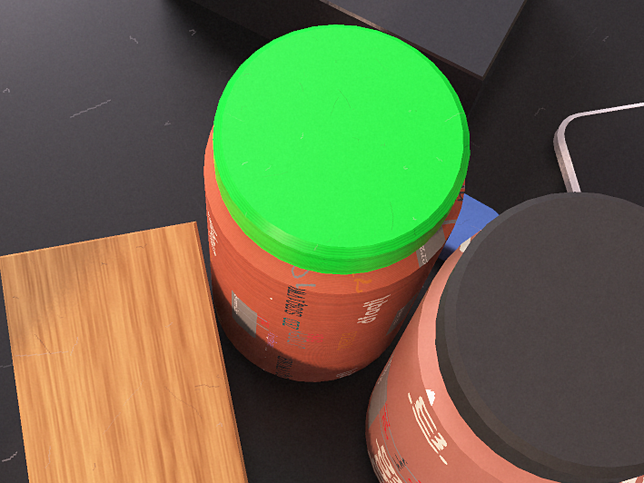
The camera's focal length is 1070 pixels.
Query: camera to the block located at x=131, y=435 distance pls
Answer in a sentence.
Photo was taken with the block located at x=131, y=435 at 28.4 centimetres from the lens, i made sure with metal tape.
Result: The block located at x=131, y=435 has a depth from the camera of 28.4 centimetres.
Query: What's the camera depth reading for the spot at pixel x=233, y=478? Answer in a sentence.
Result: Measured from the camera, the spot at pixel x=233, y=478 is 28.2 centimetres away.
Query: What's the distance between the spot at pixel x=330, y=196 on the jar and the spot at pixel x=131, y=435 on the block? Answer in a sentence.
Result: Going straight from the spot at pixel x=330, y=196 on the jar to the spot at pixel x=131, y=435 on the block covers 9.3 centimetres.
